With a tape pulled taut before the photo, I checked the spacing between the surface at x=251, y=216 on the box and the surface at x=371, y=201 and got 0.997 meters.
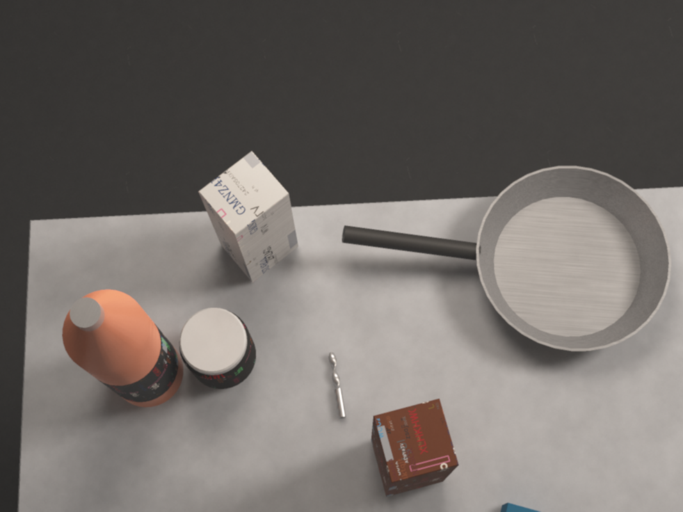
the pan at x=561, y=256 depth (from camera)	1.316 meters.
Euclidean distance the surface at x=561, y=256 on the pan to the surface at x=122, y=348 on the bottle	0.582 meters.
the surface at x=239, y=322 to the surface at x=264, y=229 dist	0.115 meters.
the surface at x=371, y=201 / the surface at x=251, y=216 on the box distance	0.997 meters.
